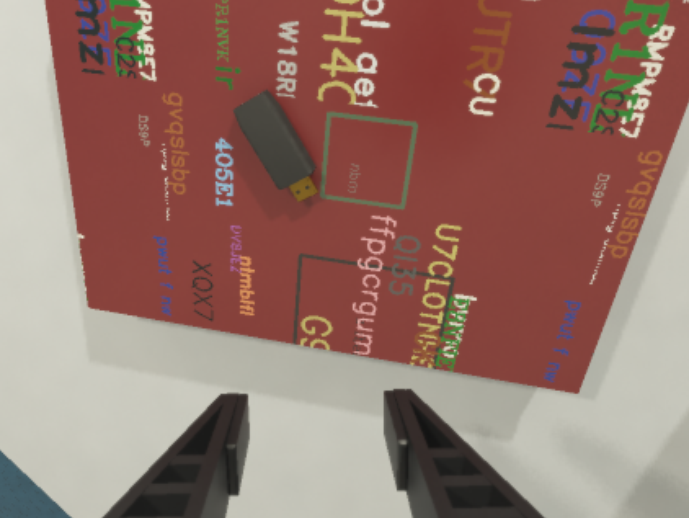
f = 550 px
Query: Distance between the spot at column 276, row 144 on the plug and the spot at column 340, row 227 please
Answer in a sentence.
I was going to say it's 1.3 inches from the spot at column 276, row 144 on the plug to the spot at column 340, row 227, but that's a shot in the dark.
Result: The straight-line distance between the spot at column 276, row 144 on the plug and the spot at column 340, row 227 is 1.5 inches.
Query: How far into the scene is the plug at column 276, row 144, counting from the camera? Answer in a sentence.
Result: The camera sees the plug at column 276, row 144 at a depth of 6.8 inches.
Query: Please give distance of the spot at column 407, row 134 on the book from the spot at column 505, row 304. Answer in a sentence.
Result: As the crow flies, the spot at column 407, row 134 on the book to the spot at column 505, row 304 is 2.8 inches.
